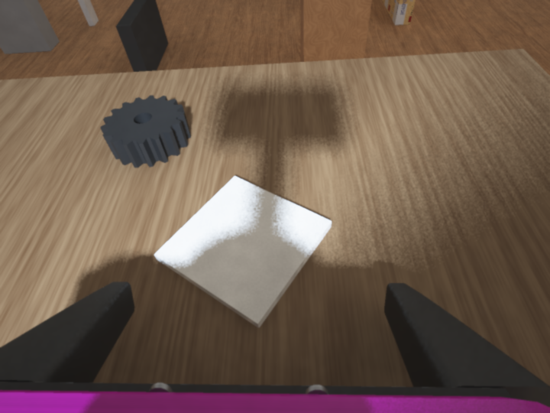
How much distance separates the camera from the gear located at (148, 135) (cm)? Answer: 19.5 centimeters or so.
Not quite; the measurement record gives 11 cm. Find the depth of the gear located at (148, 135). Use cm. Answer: Based on your figure, 11 centimeters.
